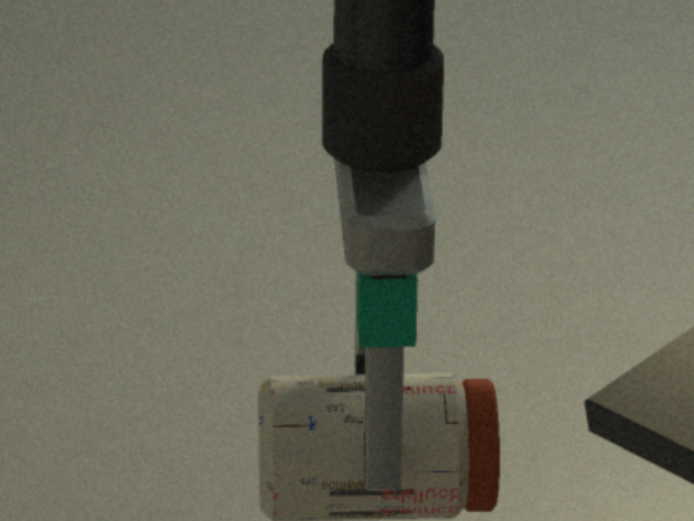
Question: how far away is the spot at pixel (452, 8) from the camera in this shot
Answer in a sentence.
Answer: I'd say 3.96 meters.

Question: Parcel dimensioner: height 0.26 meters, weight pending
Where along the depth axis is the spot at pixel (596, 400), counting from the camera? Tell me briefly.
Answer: Approximately 1.86 meters.

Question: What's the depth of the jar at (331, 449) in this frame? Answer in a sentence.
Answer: I'd estimate 1.29 meters.

